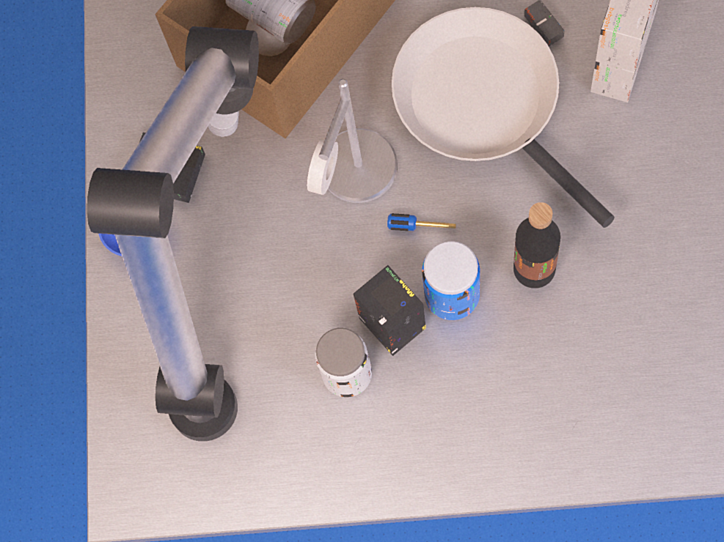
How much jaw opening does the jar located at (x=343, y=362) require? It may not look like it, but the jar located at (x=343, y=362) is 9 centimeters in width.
9 centimeters.
